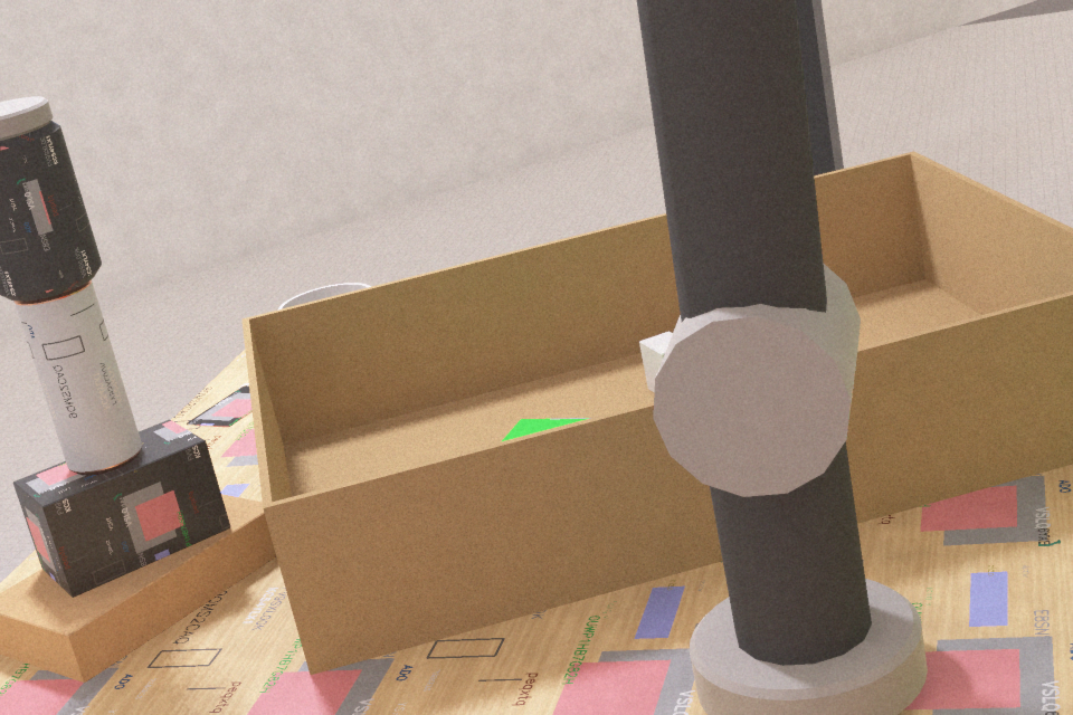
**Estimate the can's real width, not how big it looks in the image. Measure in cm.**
5.2 cm.

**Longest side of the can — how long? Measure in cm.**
12.8 cm.

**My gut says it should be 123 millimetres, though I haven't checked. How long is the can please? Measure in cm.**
12.8 cm.

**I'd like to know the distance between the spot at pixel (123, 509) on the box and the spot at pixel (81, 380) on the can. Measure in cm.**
9.6 cm.

